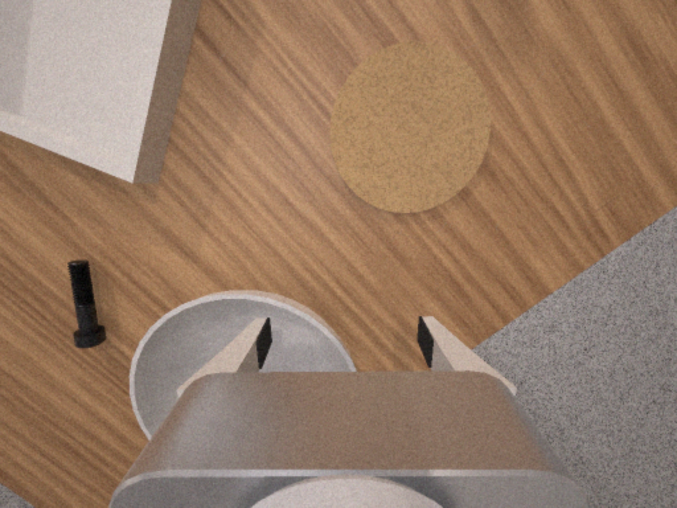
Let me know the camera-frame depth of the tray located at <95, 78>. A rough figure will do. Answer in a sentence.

It's roughly 0.18 m from the lens.

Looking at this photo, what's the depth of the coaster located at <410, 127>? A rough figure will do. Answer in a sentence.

That's 0.18 m.

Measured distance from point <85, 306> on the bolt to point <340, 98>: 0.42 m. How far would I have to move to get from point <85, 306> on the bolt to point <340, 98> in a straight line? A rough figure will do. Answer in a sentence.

I get 0.42 m.

